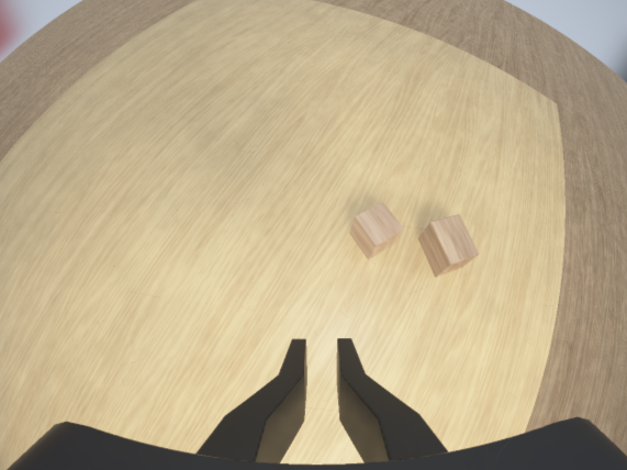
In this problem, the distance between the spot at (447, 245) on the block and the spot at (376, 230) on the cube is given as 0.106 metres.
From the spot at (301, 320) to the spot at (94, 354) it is 0.327 metres.
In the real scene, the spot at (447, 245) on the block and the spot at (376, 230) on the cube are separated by 0.106 metres, point to point.
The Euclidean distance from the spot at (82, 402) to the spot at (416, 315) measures 0.528 metres.
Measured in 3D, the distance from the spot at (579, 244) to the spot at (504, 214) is 1.686 metres.
